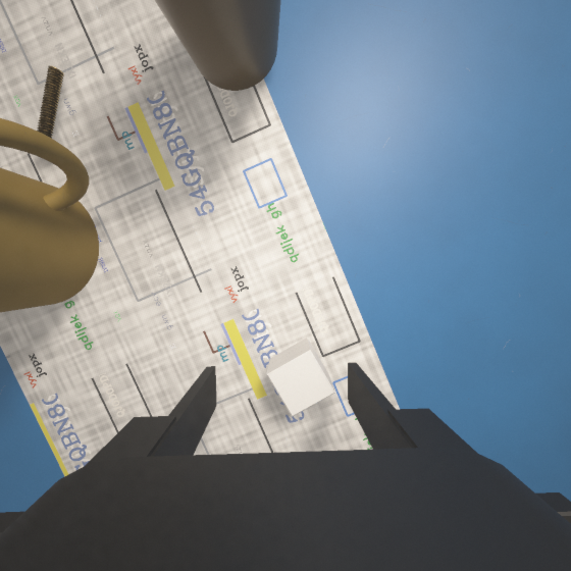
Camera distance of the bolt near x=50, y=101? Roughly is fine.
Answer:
7 inches
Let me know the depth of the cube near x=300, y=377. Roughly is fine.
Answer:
6 inches
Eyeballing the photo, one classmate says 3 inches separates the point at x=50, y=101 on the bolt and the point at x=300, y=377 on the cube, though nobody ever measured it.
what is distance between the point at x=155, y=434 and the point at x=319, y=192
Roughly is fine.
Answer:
6 inches
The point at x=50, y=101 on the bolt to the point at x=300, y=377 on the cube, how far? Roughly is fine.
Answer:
9 inches
